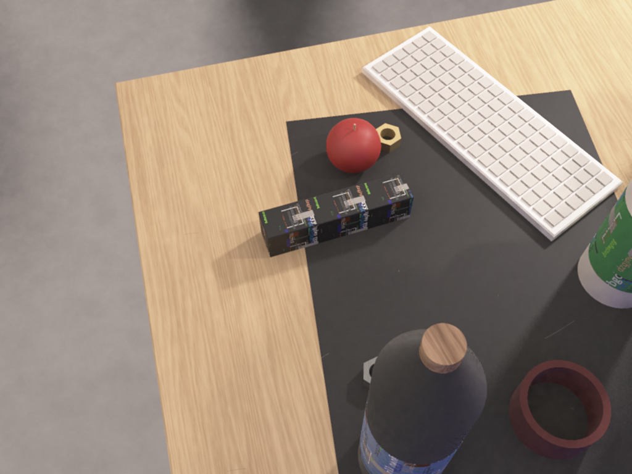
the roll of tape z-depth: 75.7 cm.
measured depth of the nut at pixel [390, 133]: 95 cm.
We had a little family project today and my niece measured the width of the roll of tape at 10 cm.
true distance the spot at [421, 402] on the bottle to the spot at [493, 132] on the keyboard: 52.4 cm.
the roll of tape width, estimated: 10 cm.
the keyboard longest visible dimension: 35.1 cm.
